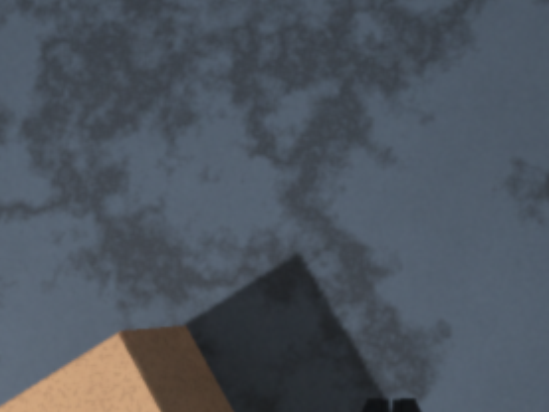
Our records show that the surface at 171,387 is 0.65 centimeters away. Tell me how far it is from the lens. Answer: I think there's been a mix-up: it looks like 21.4 centimeters, not 0.65 centimeters.
